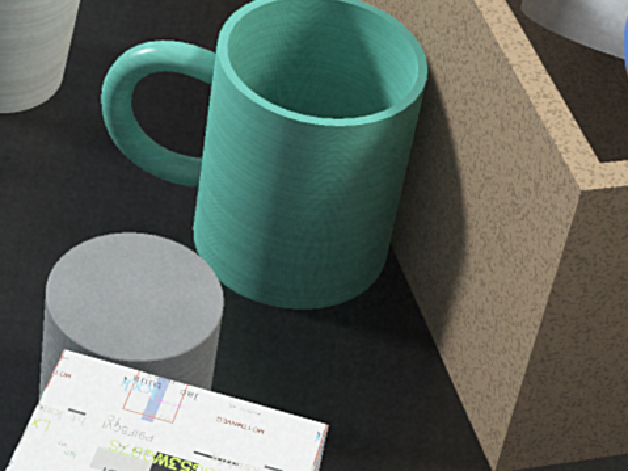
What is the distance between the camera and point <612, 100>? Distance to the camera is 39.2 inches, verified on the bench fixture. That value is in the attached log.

39.2 inches

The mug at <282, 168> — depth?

about 31.8 inches

